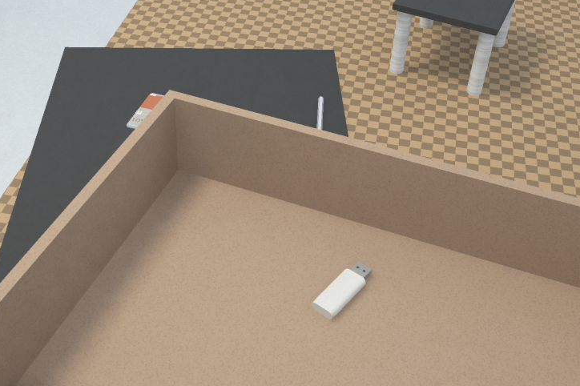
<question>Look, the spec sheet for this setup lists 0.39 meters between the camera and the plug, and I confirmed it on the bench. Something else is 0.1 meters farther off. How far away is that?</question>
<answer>0.49 meters</answer>
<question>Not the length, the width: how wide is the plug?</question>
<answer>about 0.012 meters</answer>
